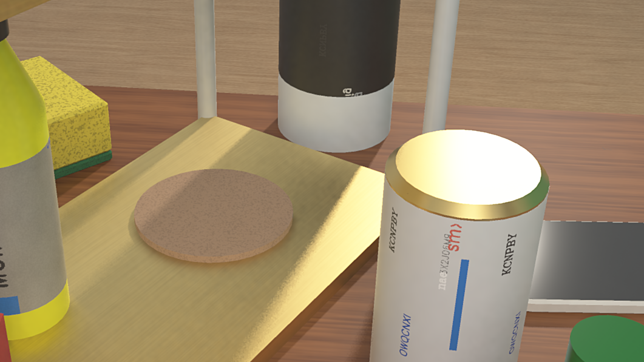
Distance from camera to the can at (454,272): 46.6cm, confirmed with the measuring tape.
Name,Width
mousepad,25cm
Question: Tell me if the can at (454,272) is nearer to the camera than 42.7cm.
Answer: no

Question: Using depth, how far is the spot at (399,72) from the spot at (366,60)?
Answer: 214.9cm

